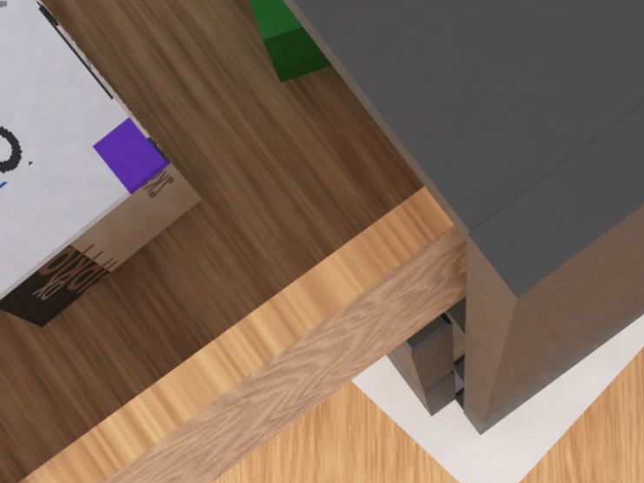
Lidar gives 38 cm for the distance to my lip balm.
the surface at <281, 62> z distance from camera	33.8 cm
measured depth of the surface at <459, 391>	60.3 cm
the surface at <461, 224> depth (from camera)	21.5 cm
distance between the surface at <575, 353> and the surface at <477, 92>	31.2 cm
